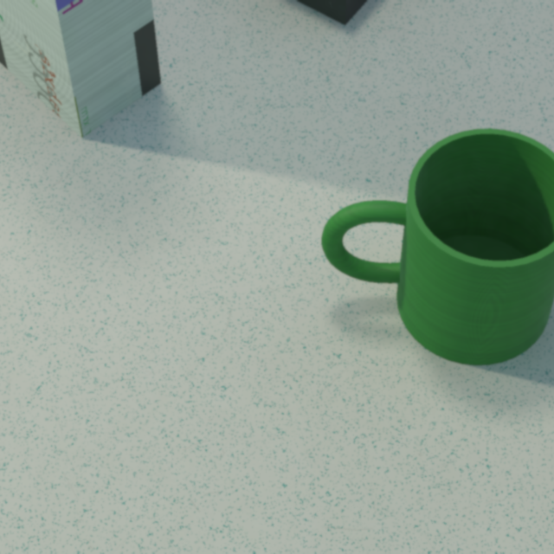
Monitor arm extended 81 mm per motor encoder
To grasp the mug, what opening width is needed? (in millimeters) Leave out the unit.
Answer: 106
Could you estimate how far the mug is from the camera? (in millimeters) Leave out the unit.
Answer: 703
